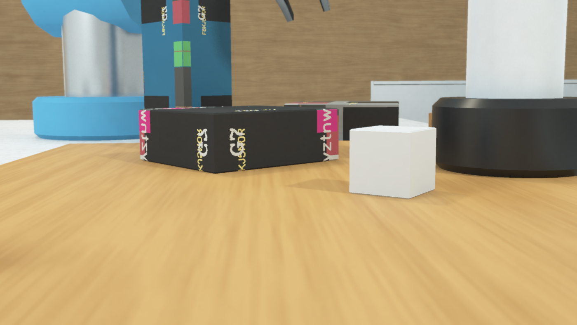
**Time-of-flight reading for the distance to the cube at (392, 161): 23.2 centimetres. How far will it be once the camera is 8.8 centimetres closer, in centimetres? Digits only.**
14.4

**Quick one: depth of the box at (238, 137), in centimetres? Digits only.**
30.6

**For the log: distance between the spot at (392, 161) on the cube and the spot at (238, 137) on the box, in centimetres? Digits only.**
9.8

